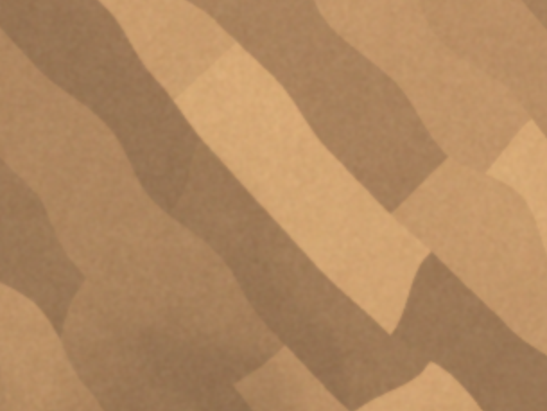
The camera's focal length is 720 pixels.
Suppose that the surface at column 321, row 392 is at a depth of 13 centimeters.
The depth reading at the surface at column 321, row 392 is 13 centimeters.
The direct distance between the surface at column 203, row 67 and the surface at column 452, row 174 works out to 5 centimeters.
